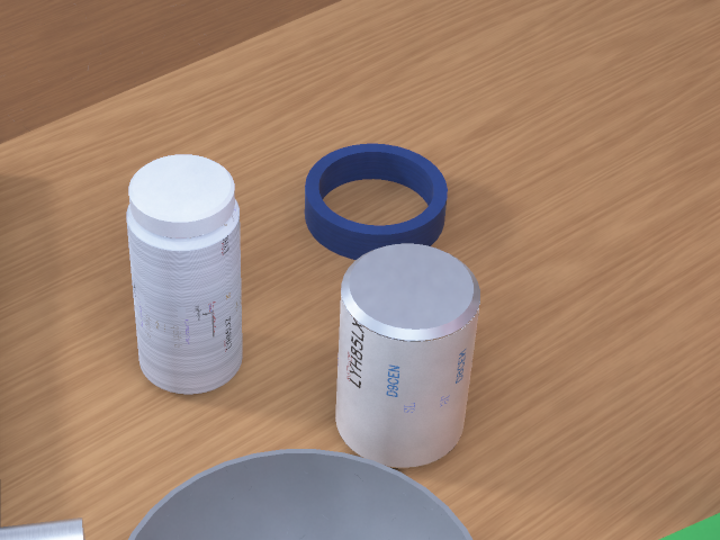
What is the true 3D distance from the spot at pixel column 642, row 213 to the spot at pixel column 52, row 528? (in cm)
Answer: 45.9
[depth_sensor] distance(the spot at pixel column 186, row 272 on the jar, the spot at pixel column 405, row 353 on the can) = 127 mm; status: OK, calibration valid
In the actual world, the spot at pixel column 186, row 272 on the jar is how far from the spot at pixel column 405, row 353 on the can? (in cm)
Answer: 12.7
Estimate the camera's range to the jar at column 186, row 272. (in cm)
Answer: 78.9
